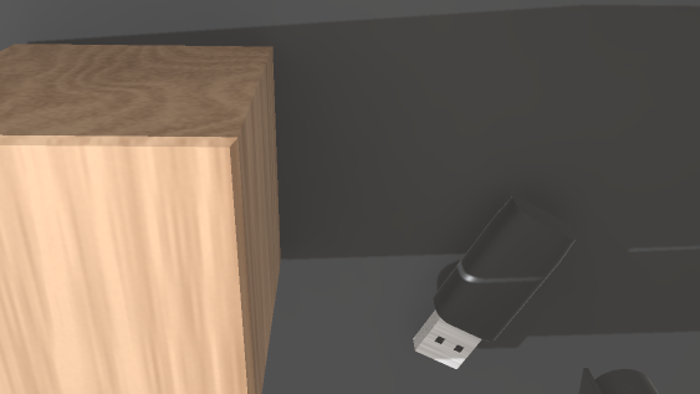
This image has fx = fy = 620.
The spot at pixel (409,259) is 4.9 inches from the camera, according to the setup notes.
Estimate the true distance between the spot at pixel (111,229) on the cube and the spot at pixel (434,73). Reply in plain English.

Measured point to point, the spot at pixel (111,229) on the cube and the spot at pixel (434,73) are 2.4 inches apart.

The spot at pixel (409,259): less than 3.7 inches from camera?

No

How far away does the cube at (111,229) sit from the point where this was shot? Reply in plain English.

In camera coordinates, the cube at (111,229) has a depth of 2.8 inches.

